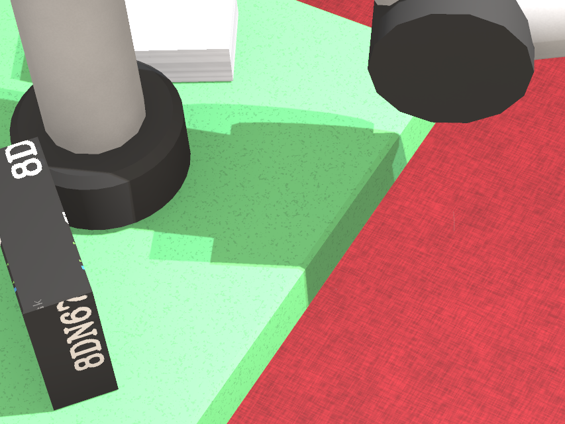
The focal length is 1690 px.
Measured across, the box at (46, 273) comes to 1 inch.
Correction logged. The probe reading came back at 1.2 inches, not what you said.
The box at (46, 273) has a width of 1.2 inches.
